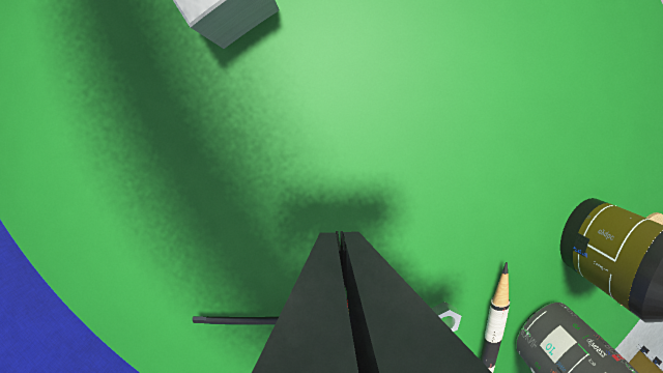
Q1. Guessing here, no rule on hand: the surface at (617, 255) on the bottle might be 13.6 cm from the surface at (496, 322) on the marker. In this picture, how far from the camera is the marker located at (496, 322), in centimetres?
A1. 17.2 cm.

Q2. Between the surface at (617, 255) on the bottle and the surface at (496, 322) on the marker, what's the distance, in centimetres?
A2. 9 cm.

